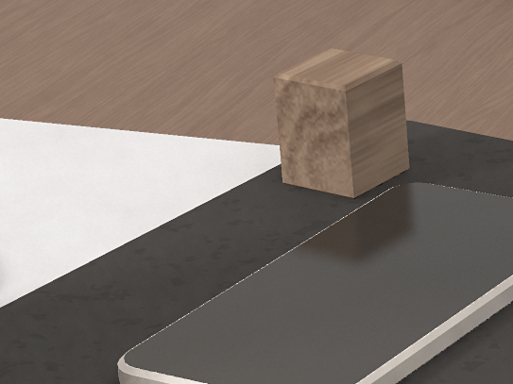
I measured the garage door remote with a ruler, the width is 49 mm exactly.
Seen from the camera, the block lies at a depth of 1016 mm.
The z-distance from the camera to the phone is 932 mm.
